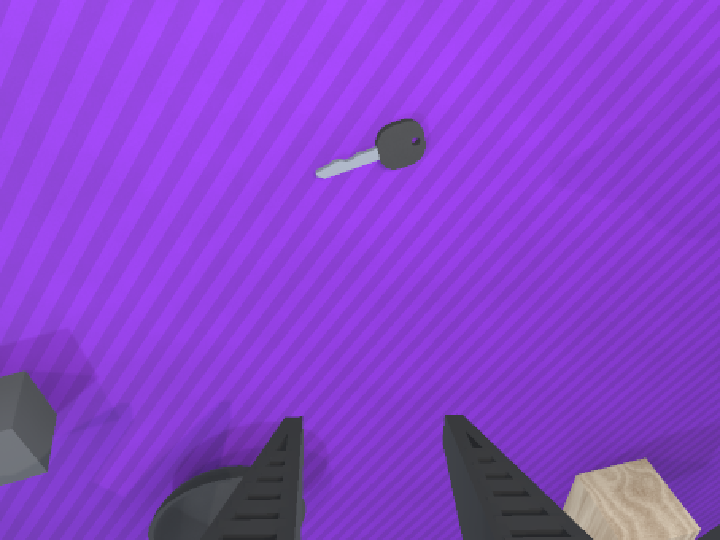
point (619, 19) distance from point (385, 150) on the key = 0.11 metres
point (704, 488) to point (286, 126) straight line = 0.546 metres
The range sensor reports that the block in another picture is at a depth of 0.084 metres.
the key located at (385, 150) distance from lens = 0.252 metres
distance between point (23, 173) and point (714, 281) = 0.386 metres
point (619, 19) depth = 0.25 metres
